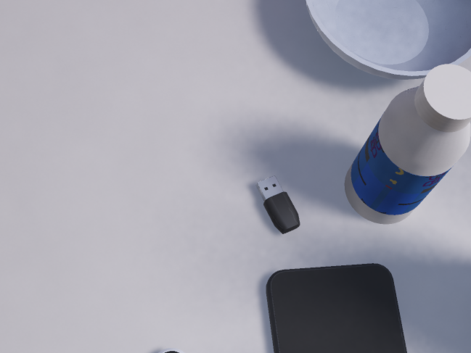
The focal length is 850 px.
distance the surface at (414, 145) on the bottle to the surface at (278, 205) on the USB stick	9.5 centimeters
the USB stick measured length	3.4 centimeters
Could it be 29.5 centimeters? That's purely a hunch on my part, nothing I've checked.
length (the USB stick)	3.4 centimeters
